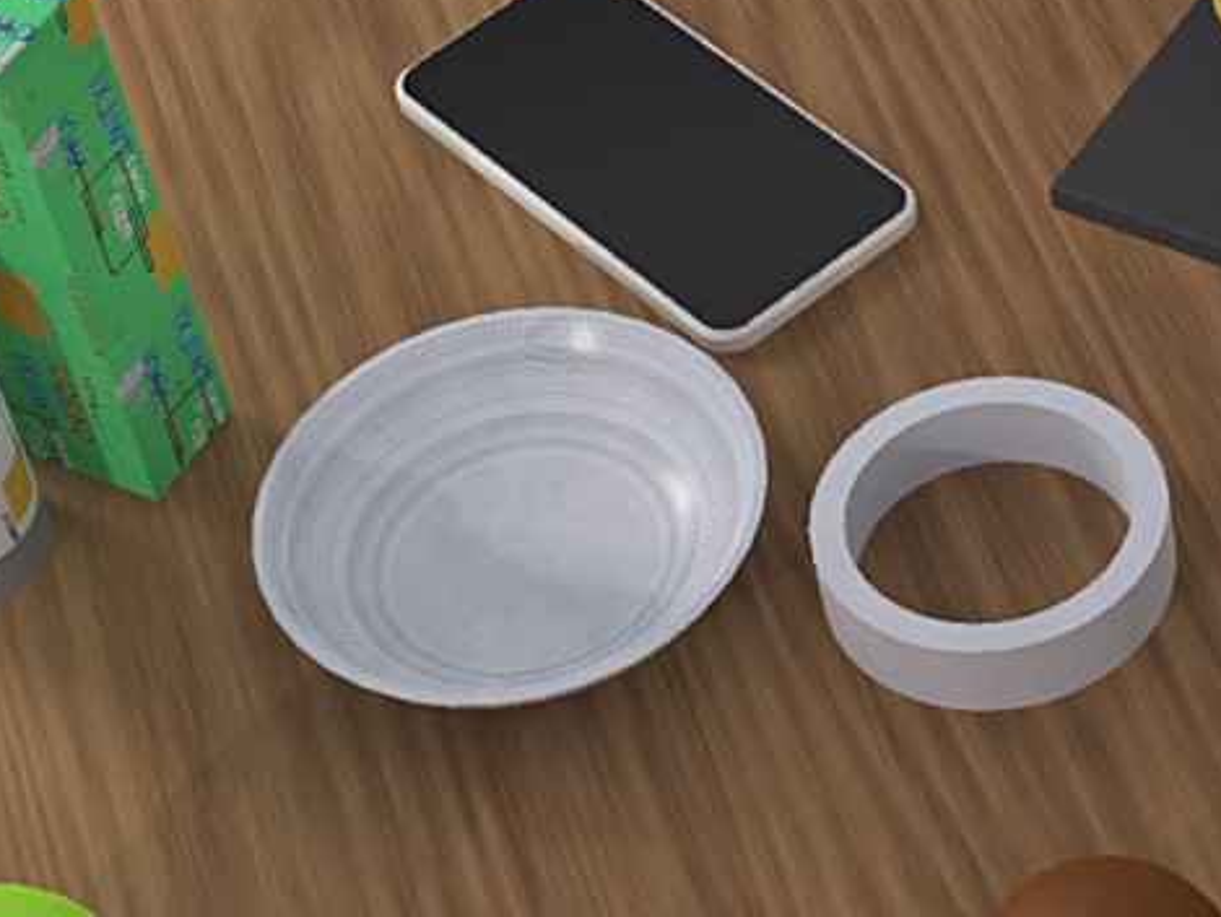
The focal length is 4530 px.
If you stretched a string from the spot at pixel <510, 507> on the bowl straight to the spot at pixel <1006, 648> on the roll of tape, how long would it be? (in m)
0.159 m.
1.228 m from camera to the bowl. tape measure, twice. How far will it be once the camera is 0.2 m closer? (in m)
1.028 m.
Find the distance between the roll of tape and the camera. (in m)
1.145 m.
